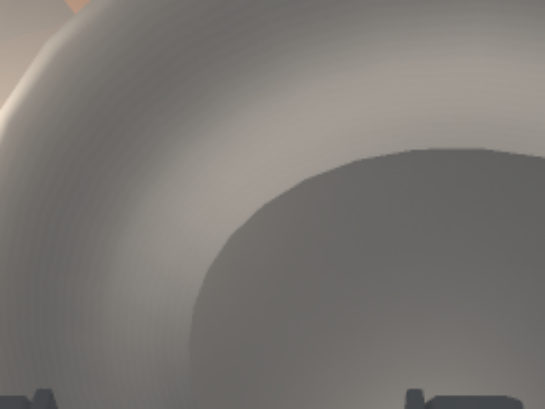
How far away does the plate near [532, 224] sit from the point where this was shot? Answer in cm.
15 cm
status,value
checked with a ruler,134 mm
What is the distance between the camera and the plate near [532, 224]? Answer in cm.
13.4 cm
